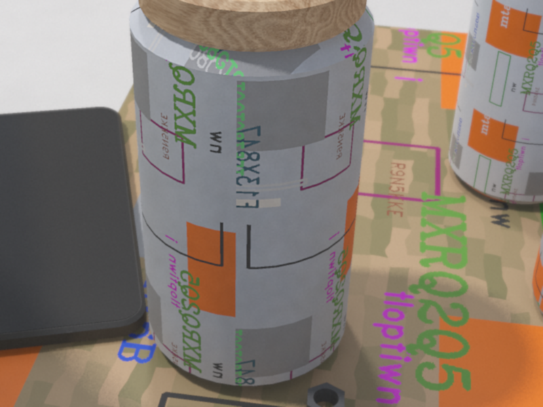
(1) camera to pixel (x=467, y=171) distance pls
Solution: About 44.5 centimetres.
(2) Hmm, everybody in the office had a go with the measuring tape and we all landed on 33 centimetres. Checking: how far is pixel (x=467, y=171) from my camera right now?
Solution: It's 33 centimetres.
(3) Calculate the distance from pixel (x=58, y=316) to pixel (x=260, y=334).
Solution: I get 6.3 centimetres.
